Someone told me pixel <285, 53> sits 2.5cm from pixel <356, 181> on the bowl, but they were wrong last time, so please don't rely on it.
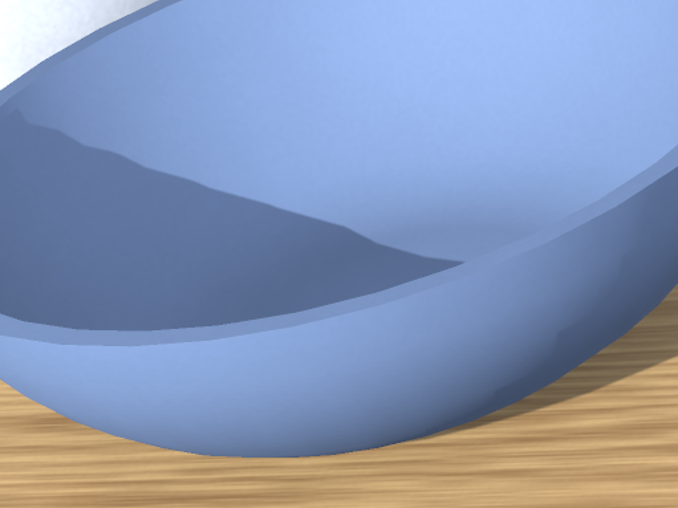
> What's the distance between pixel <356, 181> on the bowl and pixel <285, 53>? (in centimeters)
1.8 centimeters
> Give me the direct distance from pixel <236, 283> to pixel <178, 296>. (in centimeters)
0.7 centimeters
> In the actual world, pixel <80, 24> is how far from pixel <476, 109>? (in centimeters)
4.8 centimeters
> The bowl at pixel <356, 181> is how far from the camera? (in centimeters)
50.5 centimeters
